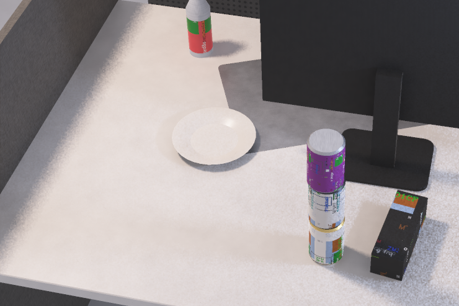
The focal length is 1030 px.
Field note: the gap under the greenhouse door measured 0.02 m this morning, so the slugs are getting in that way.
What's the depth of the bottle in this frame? 2.6 m
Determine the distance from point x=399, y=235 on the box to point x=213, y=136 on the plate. 0.55 m
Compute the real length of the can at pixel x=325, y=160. 0.13 m
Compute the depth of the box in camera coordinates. 2.14 m
